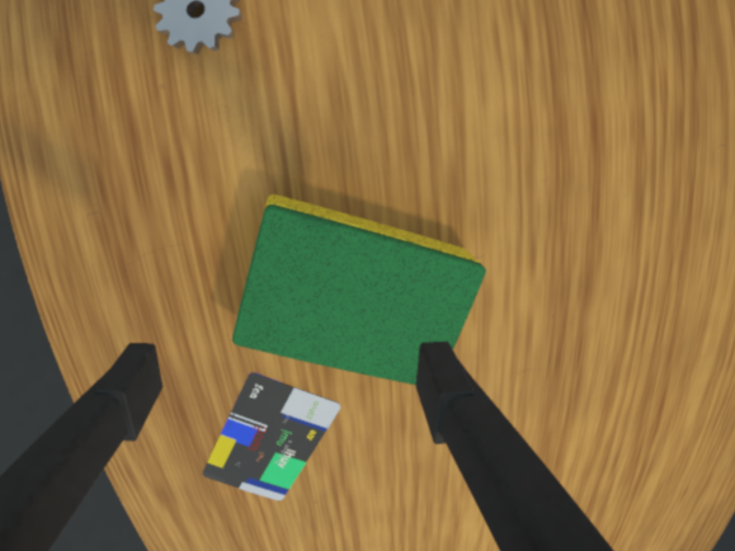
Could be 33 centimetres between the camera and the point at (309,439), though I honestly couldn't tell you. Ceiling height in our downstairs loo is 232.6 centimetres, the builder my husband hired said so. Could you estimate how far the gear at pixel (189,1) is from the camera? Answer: It's 16.3 centimetres away.
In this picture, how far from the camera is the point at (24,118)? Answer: 17.6 centimetres or so.
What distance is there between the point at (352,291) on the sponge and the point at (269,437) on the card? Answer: Close to 11.3 centimetres.
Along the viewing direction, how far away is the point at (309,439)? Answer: I'd estimate 26 centimetres.
